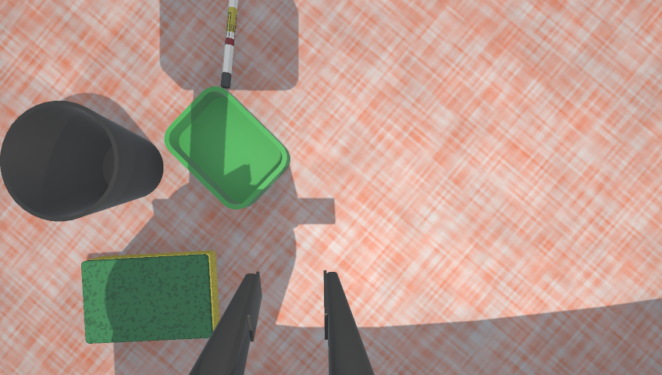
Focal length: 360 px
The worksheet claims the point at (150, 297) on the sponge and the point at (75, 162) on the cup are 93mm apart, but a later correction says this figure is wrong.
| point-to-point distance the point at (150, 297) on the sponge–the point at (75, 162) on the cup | 129mm. |
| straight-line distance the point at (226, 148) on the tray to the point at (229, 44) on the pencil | 93mm. |
